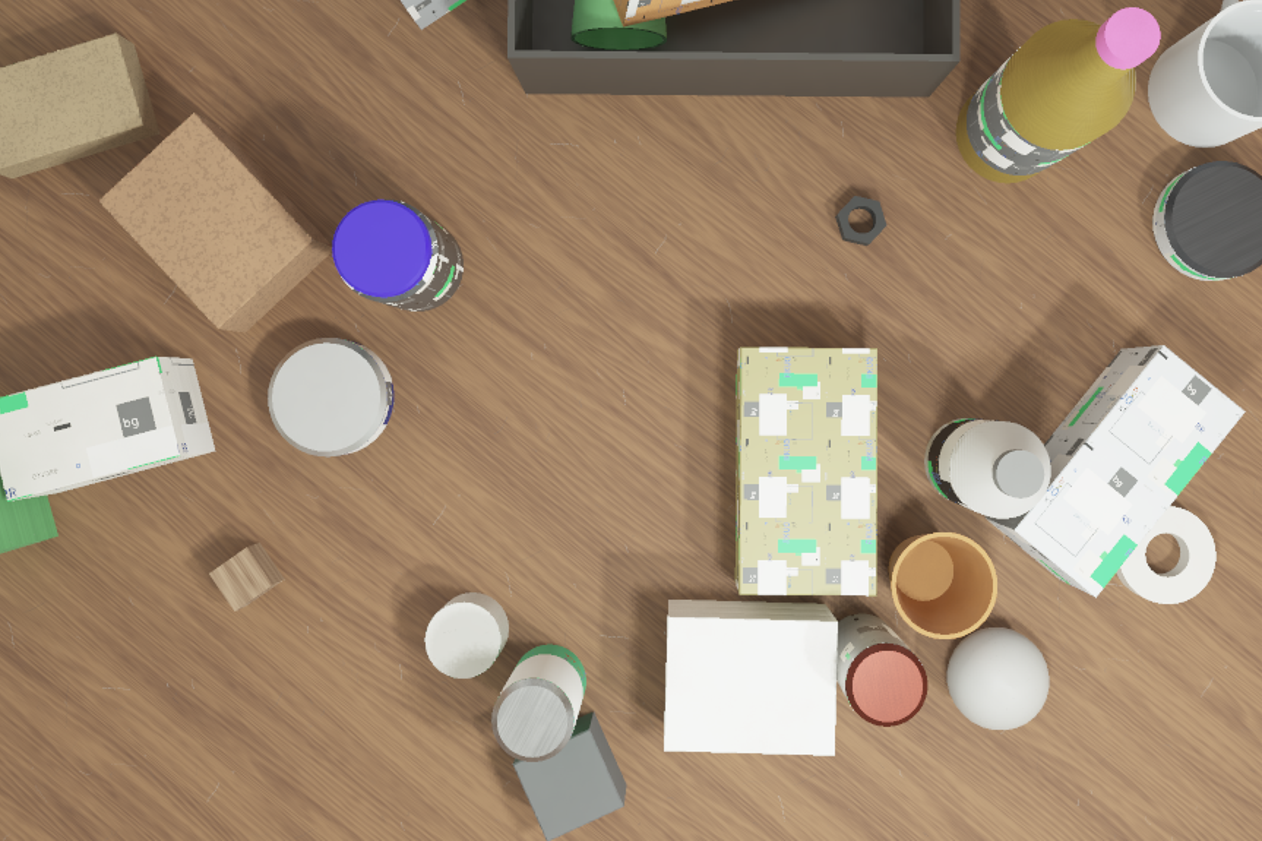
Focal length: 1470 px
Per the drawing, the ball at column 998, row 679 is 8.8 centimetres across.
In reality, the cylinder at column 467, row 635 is 6.6 centimetres wide.
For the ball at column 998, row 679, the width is 8.8 centimetres.
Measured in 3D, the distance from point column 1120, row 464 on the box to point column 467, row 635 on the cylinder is 60.3 centimetres.
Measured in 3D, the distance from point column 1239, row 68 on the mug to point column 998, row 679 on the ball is 63.2 centimetres.
